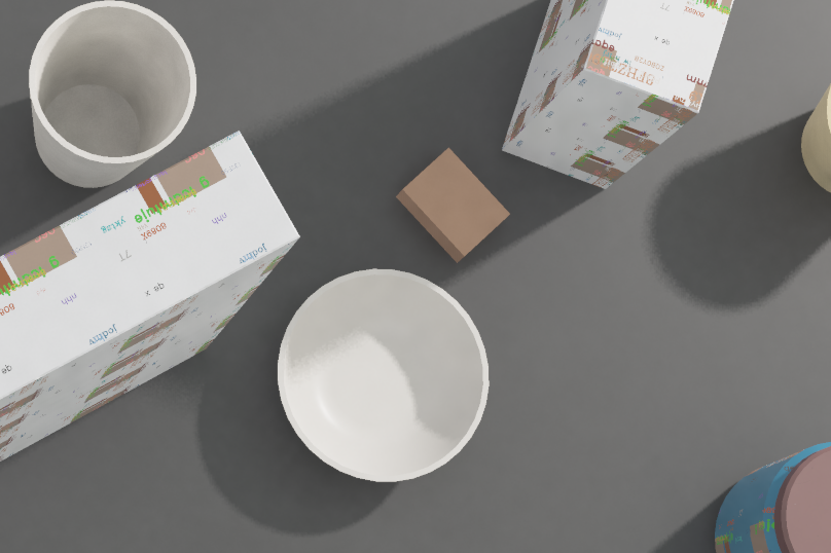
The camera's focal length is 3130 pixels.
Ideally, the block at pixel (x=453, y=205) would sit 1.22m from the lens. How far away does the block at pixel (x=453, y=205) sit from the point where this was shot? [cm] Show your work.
Physical size ~ 4.7 cm
Endpoints: (421, 171), (483, 238)
Apparent size = sqrt((483 - 421)**2 + (238 - 171)**2) = 91 px
Depth = focal length * physical size / apparent size = 3130 * 4.7 / 91 = 161.7 cm
